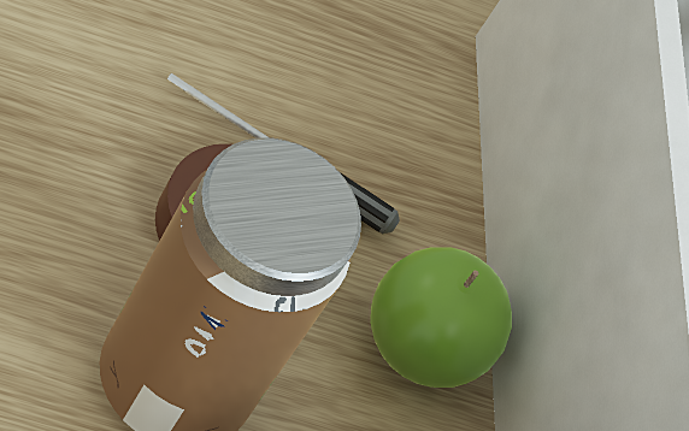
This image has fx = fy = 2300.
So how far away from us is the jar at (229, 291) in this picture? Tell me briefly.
Somewhere near 828 millimeters.
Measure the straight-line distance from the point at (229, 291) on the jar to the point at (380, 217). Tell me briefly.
Around 193 millimeters.
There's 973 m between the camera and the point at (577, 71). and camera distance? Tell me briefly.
Roughly 973 millimeters. The 973 m figure must have the wrong number or unit.
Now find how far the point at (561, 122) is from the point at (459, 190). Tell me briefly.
I get 85 millimeters.
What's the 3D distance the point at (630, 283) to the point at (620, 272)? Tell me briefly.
11 millimeters
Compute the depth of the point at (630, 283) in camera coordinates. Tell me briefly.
It's roughly 883 millimeters from the lens.
